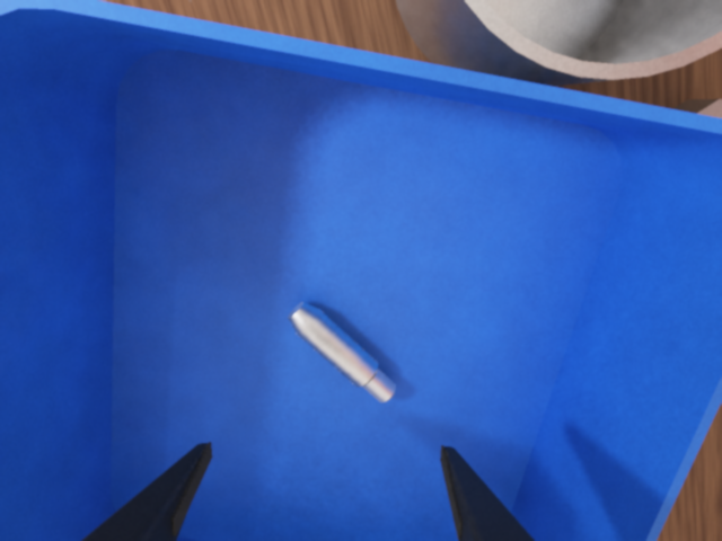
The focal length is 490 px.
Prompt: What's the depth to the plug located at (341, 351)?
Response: 7.5 in

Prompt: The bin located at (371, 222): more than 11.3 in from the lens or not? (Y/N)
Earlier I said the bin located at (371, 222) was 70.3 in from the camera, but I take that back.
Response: N

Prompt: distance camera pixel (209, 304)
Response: 7.8 in

